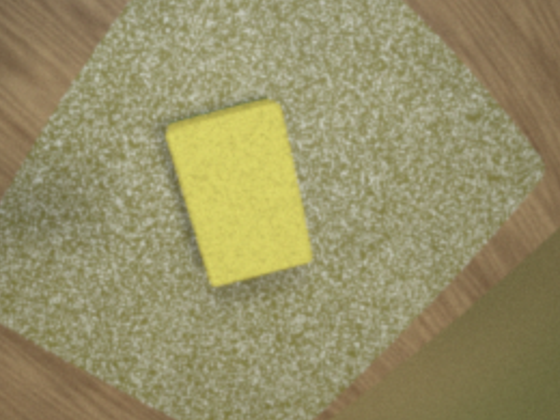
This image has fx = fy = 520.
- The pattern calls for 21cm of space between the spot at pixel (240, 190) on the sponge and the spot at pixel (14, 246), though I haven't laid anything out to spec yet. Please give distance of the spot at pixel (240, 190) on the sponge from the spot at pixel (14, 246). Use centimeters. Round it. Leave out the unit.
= 18
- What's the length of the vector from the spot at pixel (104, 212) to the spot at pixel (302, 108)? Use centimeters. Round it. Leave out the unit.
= 16
